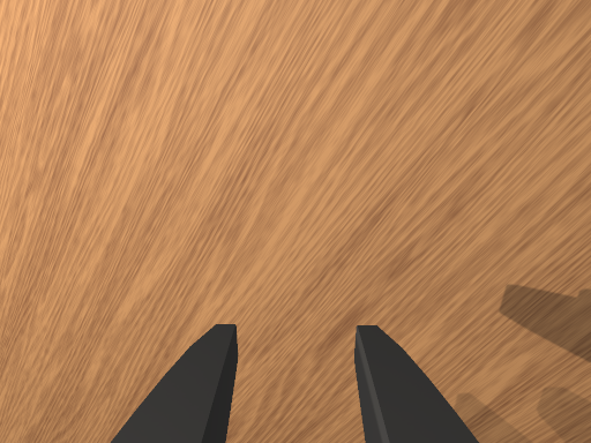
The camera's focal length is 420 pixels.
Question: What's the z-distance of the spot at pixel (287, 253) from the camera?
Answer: 253 mm

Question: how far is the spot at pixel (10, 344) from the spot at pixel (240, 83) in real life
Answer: 317 mm

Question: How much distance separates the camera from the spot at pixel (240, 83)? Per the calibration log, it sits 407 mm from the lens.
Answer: 407 mm

